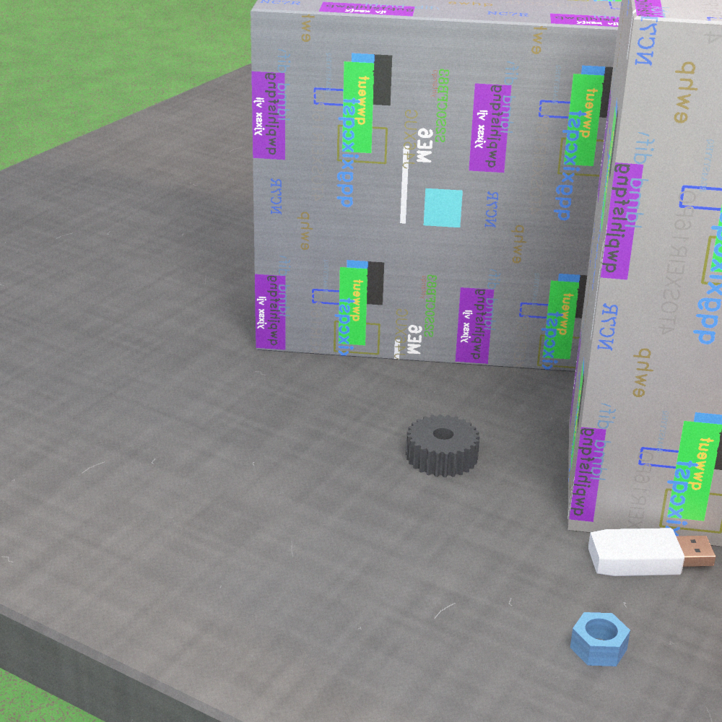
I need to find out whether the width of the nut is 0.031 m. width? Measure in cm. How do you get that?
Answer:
Distance from the camera: about 42.3 cm
Edge pixels: (571, 638), (628, 640)
Size in pixels = sqrt((628 - 571)^2 + (640 - 638)^2) = 57 px
Focal length: about 1330 px
Actual size = distance from the camera * size in pixels / focal length = 42.3 * 57 / 1330 = 1.8 cm
